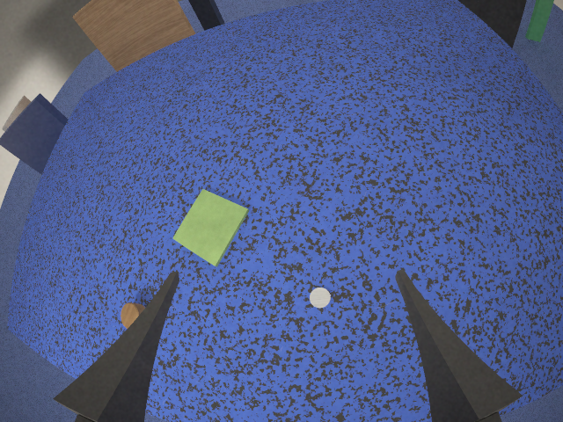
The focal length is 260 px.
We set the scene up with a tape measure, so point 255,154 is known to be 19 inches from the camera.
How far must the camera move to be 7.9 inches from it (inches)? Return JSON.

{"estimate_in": 11.1}

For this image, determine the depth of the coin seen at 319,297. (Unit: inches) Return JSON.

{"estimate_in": 13.6}

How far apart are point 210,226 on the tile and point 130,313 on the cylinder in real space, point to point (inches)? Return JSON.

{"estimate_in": 8.7}

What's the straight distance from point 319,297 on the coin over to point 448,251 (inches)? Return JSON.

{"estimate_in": 8.1}

